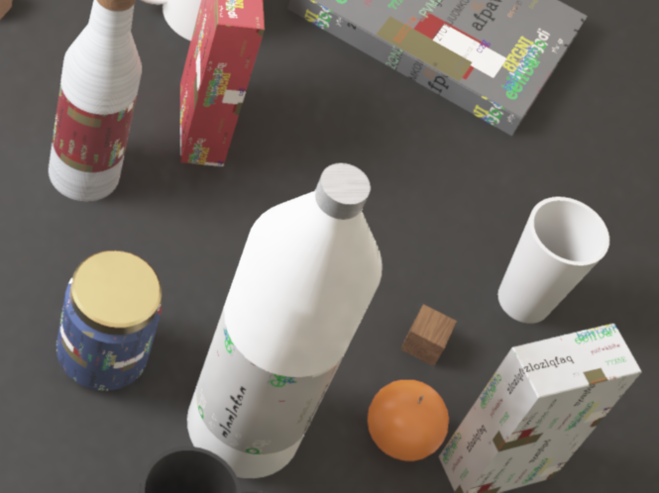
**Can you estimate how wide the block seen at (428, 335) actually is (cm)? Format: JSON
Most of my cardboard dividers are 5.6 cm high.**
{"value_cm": 3.1}

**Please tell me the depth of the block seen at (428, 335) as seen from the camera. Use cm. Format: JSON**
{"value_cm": 114}

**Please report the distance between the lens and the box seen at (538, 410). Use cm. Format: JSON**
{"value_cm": 97.6}

